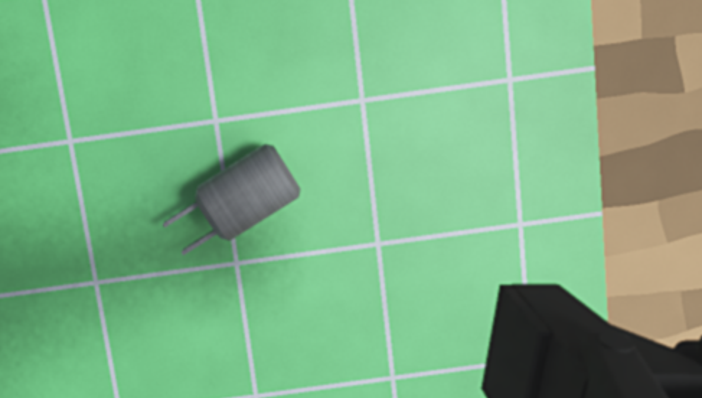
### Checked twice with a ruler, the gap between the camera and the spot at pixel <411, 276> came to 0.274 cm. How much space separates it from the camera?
I think there's been a mix-up: it looks like 0.274 meters, not 0.274 cm.

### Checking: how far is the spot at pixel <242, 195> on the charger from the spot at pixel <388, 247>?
0.069 meters.

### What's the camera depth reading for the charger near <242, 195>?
0.232 meters.

